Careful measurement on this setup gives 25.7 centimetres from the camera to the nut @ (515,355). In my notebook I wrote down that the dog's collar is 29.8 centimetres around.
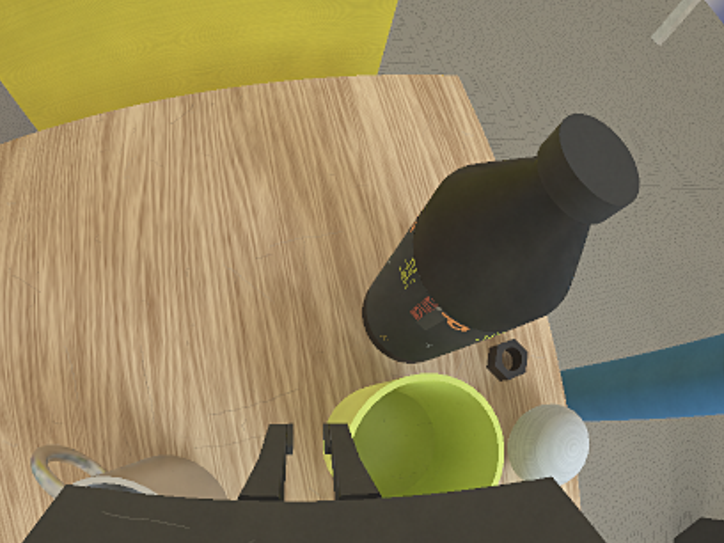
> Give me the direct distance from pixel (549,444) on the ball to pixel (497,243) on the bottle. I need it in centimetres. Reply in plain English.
Taking depth into account, pixel (549,444) on the ball and pixel (497,243) on the bottle are 14.4 centimetres apart.
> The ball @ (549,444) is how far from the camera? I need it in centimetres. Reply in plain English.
The range from the camera to the ball @ (549,444) is 20.1 centimetres.
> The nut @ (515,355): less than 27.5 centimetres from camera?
Yes
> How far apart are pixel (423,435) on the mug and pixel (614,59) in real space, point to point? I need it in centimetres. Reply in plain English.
Measured in 3D, the distance from pixel (423,435) on the mug to pixel (614,59) is 201.2 centimetres.
